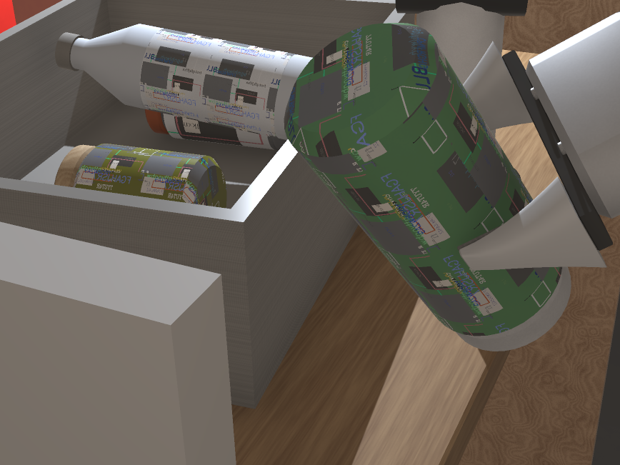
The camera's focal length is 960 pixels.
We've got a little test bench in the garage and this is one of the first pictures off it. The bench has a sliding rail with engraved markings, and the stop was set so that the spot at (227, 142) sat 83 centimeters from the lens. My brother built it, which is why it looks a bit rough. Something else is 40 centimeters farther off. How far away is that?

Going by the figure you gave, it's 123 centimeters.

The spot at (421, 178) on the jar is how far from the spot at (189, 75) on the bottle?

Straight line: 43.4 centimeters.

